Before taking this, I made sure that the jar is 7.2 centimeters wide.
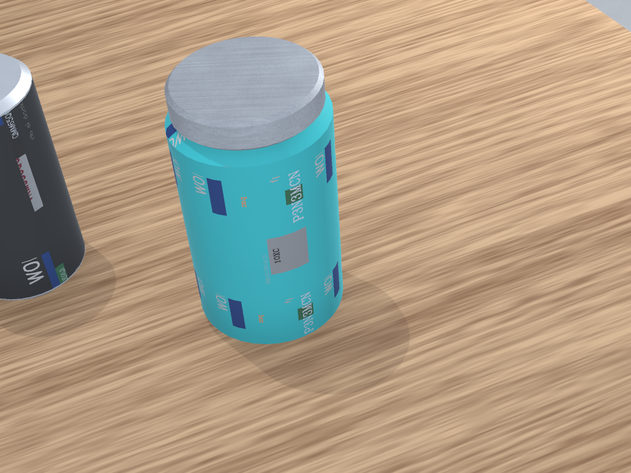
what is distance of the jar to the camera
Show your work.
True size = 7.2 cm (your figure)
Edges: (178, 194), (336, 185)
Size in the image = √((336 - 178)² + (194 - 185)²) = 158 px
Focal length ≈ 930 px
Distance from the camera = focal length × true size / size in the image = 930 × 7.2 / 158 = 42.4 cm
